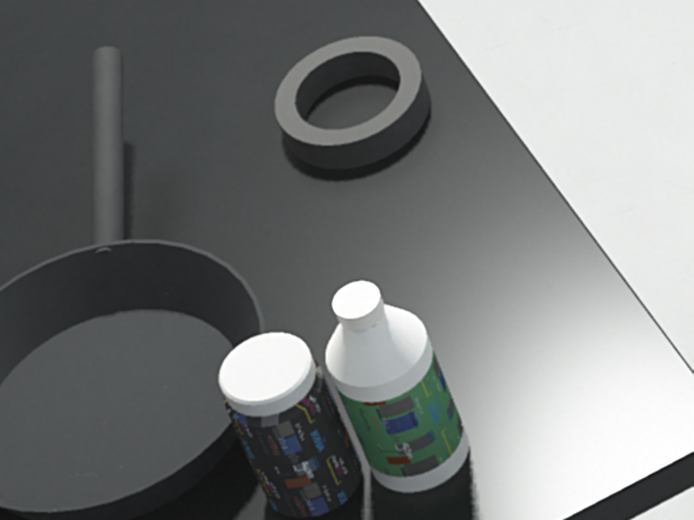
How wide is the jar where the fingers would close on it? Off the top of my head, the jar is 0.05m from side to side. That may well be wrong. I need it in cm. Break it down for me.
Distance ≈ 296.0 cm
Edges: (243, 445), (335, 405)
Apparent span = √((335 − 243)² + (445 − 405)²) = 100 px
Focal length ≈ 4680 px
True span = distance × apparent span / focal length = 296.0 × 100 / 4680 = 6.3 cm
